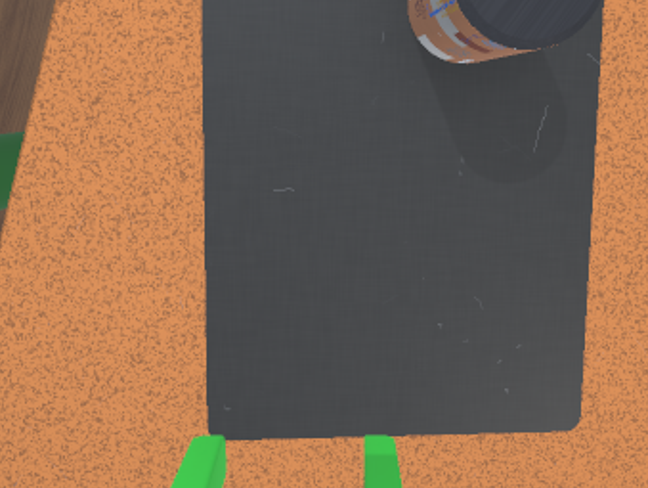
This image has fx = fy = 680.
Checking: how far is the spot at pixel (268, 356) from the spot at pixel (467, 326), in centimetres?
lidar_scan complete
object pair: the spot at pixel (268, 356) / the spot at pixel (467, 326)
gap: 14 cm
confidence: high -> Straight line: 14 cm.
